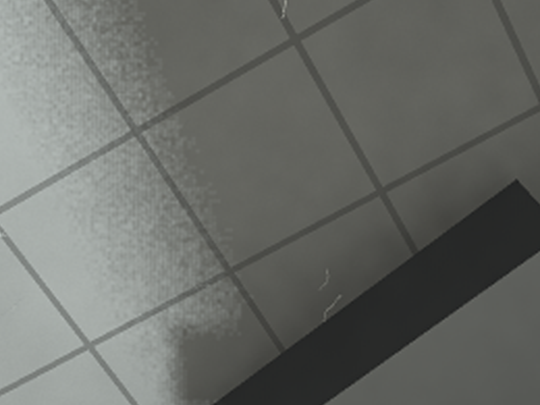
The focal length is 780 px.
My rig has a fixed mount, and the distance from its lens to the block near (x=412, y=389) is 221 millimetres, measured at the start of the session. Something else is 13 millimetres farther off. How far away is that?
234 millimetres.
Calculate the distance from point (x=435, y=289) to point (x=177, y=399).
98 millimetres.
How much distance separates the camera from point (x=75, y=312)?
253 millimetres.
